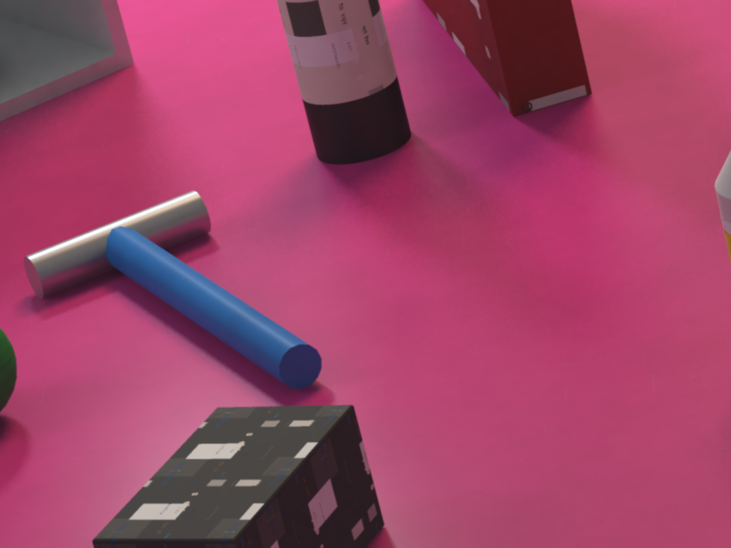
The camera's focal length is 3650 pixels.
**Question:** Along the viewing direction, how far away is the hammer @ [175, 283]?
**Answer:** 205 centimeters

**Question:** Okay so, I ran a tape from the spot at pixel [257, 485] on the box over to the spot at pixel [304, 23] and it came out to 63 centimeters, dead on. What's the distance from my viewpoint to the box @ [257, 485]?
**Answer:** 183 centimeters

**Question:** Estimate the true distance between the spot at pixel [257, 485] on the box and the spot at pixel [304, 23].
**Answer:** 63 centimeters

